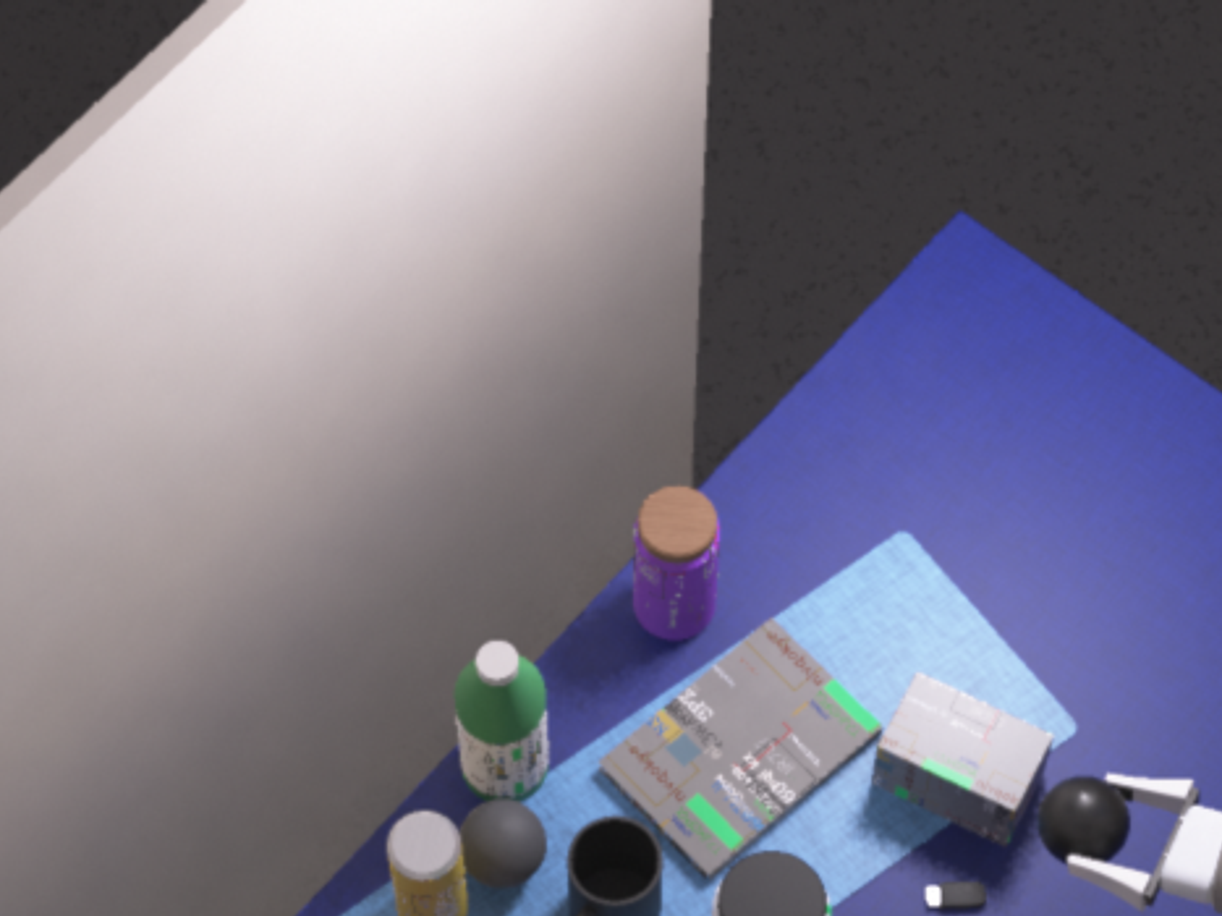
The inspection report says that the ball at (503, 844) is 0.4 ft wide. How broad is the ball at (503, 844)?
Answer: 0.4 ft.
